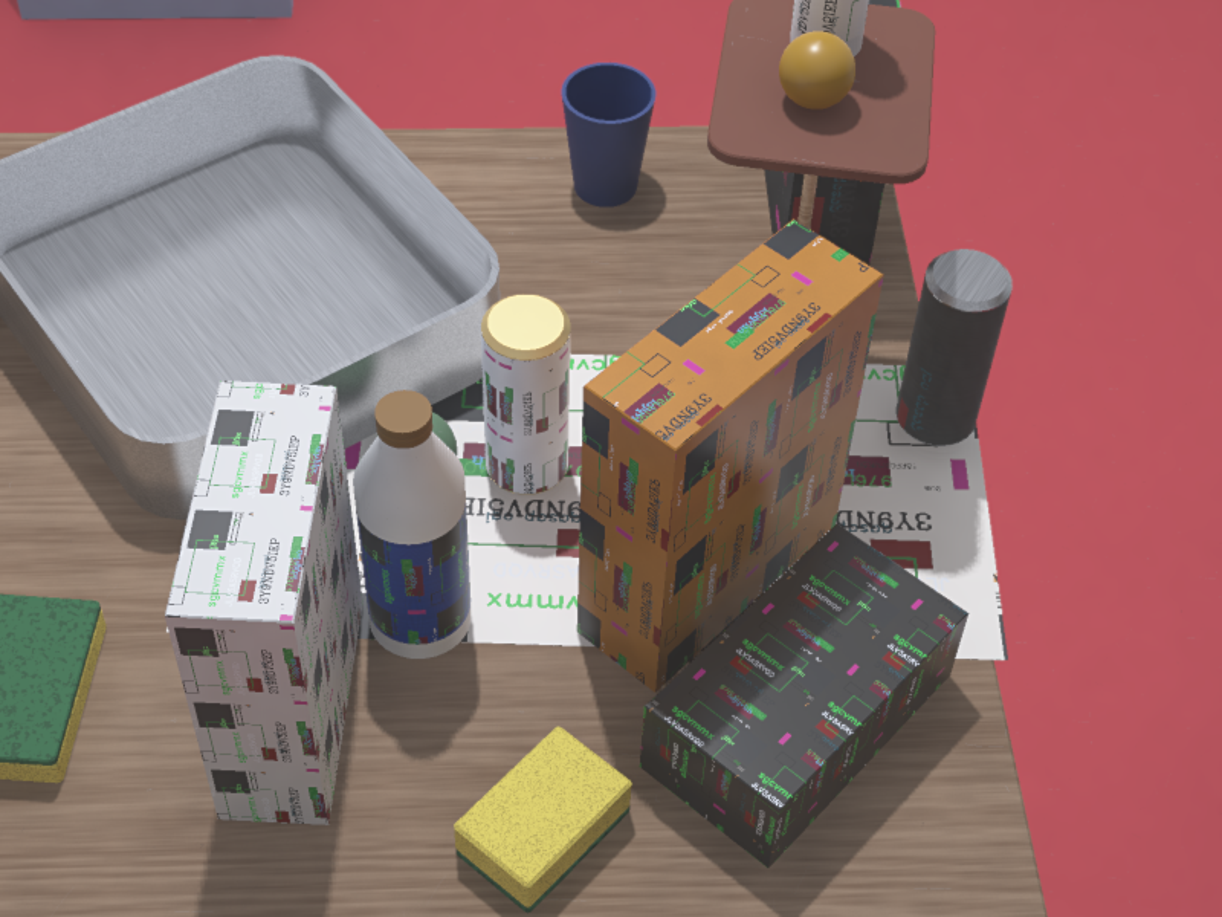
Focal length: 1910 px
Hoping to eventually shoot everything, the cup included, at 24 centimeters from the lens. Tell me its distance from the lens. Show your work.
True size ≈ 5.6 cm
Opposite edges: (567, 135), (646, 135)
Size in the image = 646 - 567 = 79 px
Distance = focal length × true size / size in the image = 1910 × 5.6 / 79 = 135.4 cm
